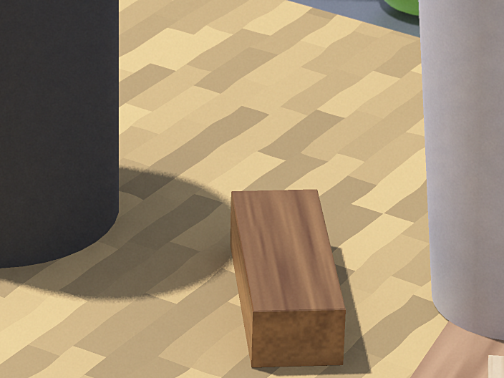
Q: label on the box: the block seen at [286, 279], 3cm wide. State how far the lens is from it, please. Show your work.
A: Physical size ≈ 3.0 cm (as stated)
Opposite edges: (238, 286), (336, 269)
Size in the image = √((336 - 238)² + (286 - 269)²) = 99 px
Focal length ≈ 2780 px
Depth = focal length × physical size / size in the image = 2780 × 3.0 / 99 = 84.2 cm
